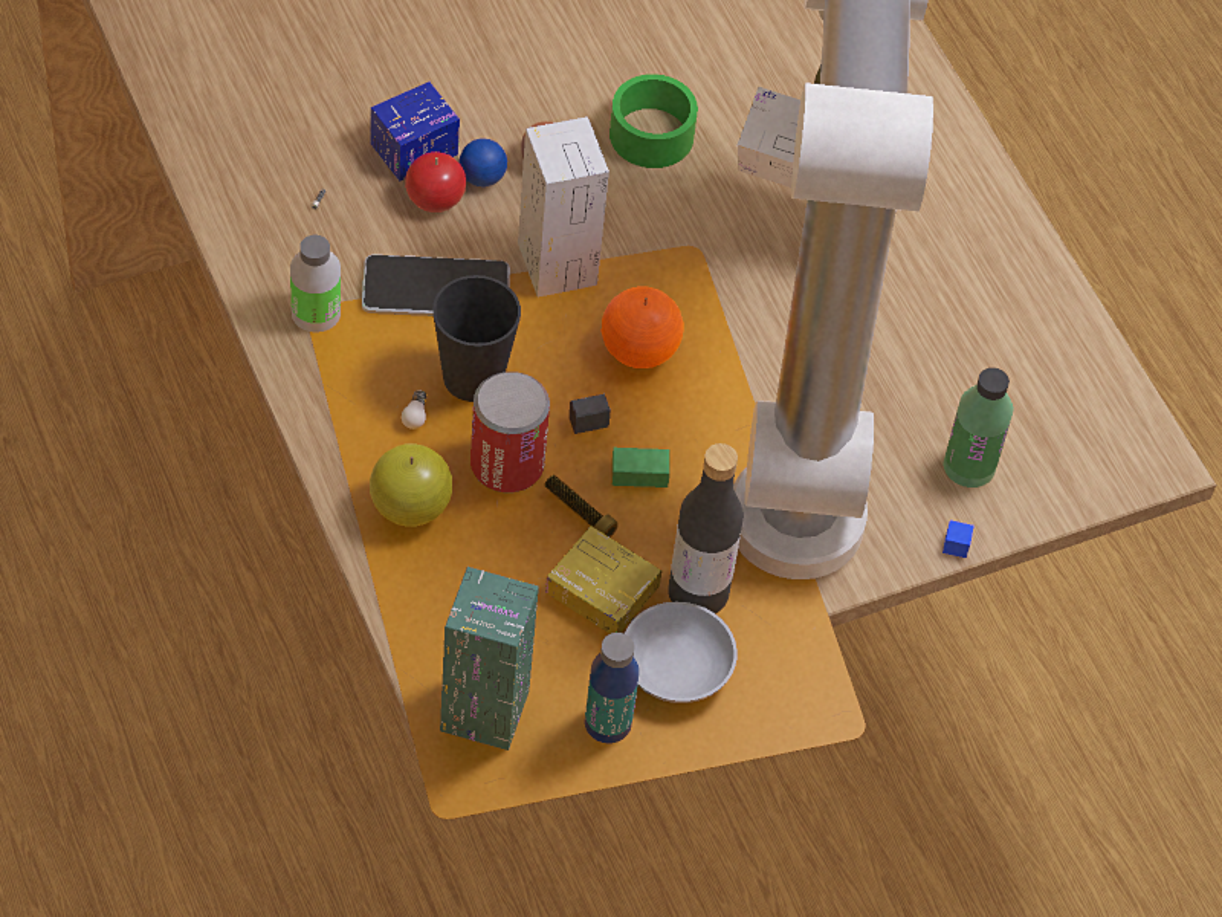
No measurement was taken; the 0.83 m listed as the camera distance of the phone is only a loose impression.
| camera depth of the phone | 3.26 m. |
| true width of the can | 0.07 m. |
